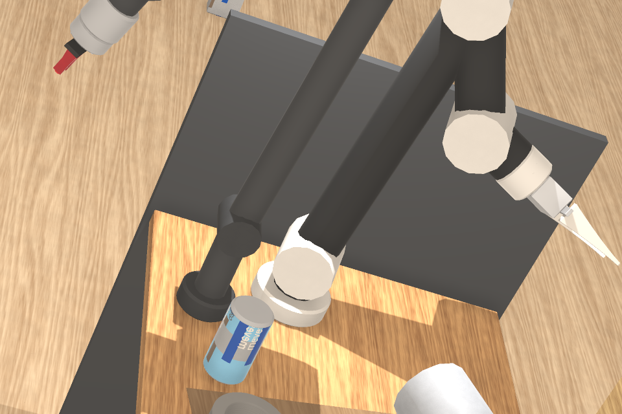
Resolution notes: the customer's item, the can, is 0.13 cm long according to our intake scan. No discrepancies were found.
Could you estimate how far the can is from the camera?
roughly 2.14 m

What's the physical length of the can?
It looks closer to 0.13 m, so I'd double-check that 0.13 cm.

